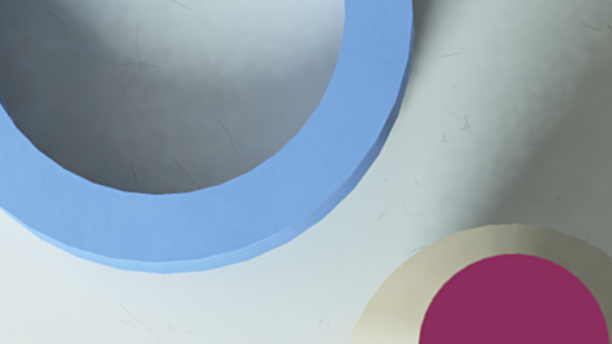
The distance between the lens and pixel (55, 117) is 36.1 in.
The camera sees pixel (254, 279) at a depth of 35.8 in.
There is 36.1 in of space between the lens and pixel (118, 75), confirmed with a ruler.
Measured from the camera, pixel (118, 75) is 36.1 in away.
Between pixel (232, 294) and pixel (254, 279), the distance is 0.2 in.
